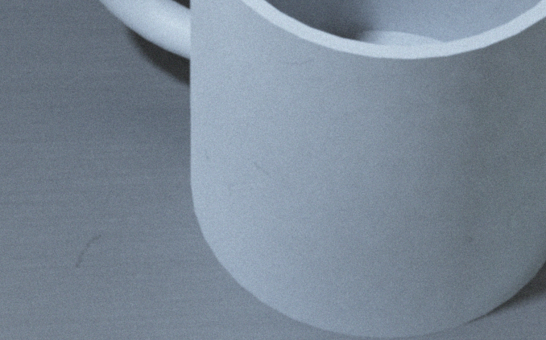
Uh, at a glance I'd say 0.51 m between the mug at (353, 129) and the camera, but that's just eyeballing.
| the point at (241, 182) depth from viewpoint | 0.76 m |
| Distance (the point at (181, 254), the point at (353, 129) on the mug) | 0.08 m |
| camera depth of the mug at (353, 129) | 0.73 m |
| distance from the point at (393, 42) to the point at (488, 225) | 0.08 m |
